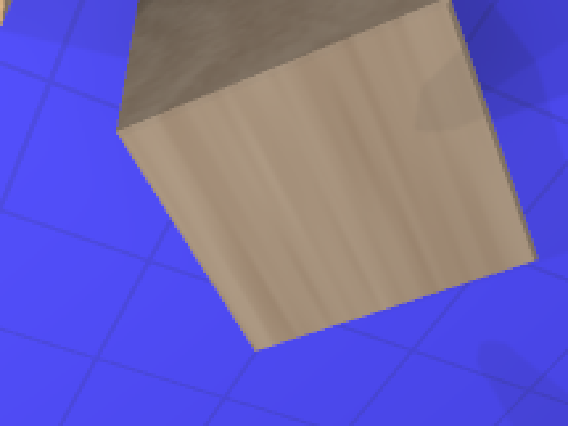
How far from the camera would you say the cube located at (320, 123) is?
16.3 cm
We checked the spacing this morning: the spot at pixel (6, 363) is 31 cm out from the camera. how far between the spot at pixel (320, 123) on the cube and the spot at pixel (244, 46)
2.2 cm
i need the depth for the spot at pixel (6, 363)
31 cm
